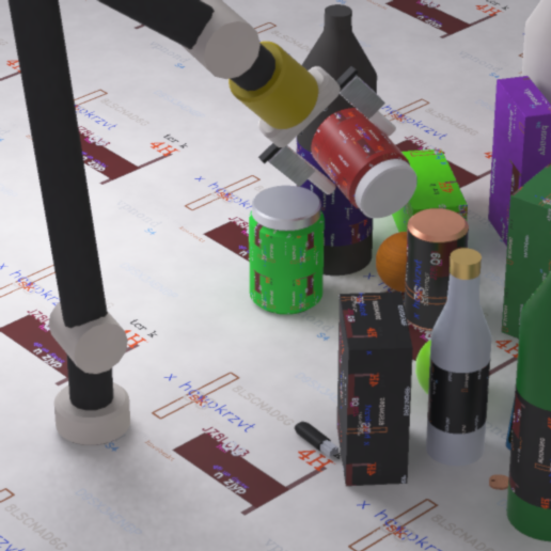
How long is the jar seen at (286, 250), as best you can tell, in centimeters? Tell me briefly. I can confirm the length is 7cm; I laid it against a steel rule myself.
7cm, going by the figure you gave.
